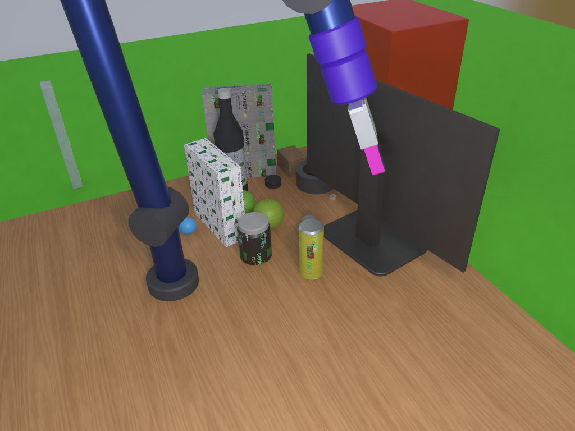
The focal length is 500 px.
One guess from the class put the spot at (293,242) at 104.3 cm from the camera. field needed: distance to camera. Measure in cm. 121.4 cm
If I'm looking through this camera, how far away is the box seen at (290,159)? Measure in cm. 143.1 cm
